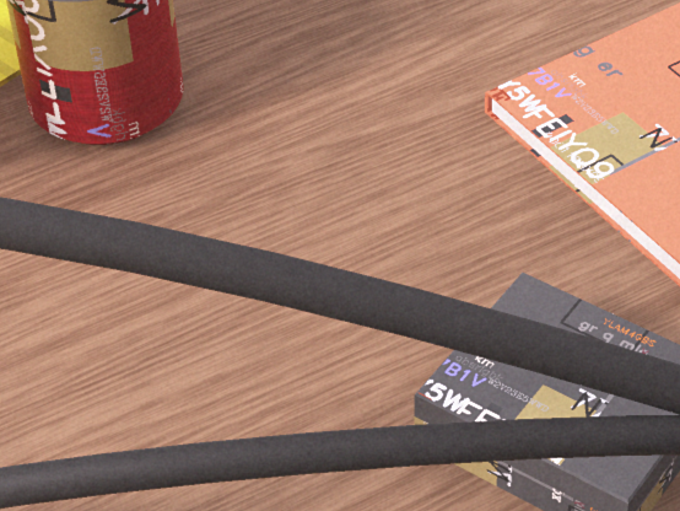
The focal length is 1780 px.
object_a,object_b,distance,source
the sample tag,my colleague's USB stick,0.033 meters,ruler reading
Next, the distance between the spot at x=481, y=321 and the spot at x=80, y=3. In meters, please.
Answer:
~0.323 meters
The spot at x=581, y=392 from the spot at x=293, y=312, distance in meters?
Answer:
Somewhere around 0.125 meters.
